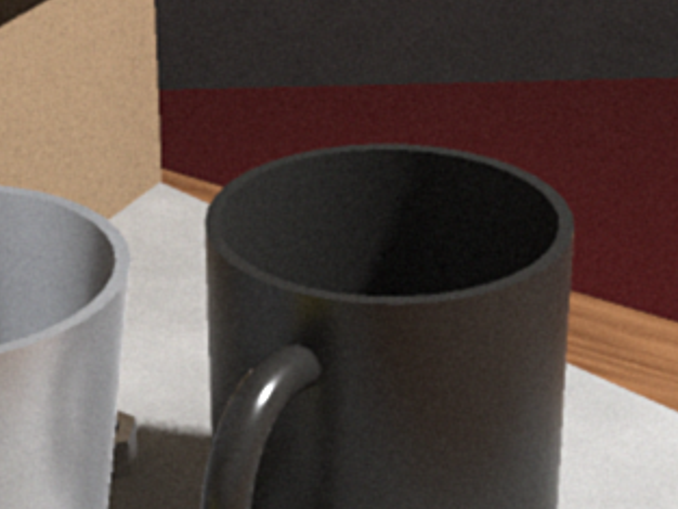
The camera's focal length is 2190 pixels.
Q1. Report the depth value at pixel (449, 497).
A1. Approximately 18 inches.

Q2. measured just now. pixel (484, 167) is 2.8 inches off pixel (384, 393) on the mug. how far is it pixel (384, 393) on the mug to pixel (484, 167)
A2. Straight line: 2.8 inches.

